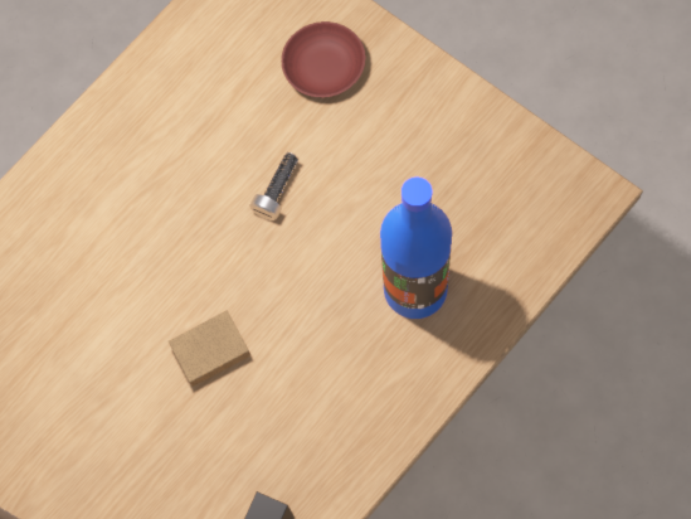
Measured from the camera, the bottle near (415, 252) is 1.35 m away.
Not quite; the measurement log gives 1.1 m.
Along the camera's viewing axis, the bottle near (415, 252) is 1.1 m out.
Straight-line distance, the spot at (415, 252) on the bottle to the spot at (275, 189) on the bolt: 0.23 m.
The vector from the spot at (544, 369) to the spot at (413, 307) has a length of 0.73 m.
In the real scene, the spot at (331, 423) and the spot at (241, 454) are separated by 0.09 m, point to point.
